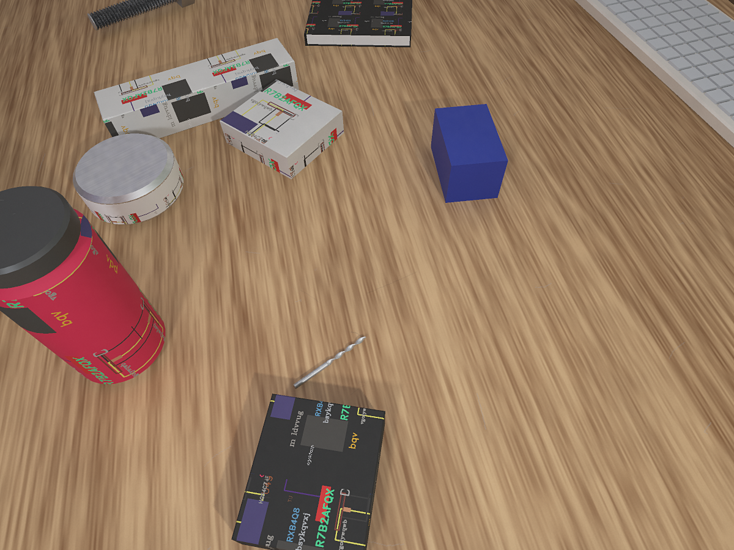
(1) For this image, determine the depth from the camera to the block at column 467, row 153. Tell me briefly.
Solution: About 0.412 m from the camera.
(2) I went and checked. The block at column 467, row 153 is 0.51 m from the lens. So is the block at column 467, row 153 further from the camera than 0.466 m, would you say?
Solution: Yes
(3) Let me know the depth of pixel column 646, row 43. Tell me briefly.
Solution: 0.674 m.
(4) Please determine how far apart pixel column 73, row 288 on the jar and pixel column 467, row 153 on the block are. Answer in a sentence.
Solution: I get 0.372 m.
